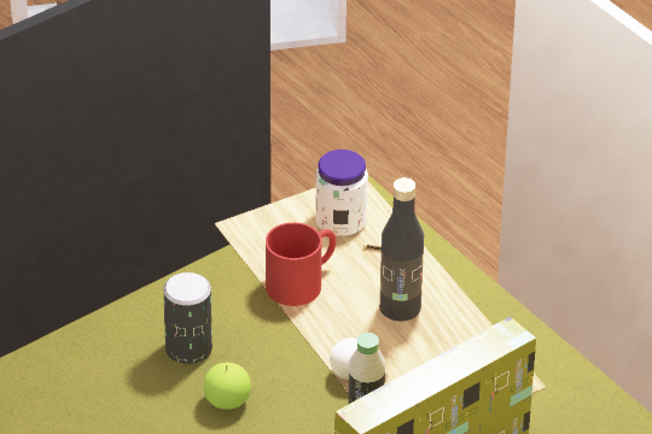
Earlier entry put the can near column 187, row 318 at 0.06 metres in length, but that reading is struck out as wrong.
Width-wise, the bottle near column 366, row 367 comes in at 0.05 metres.
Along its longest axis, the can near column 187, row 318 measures 0.13 metres.
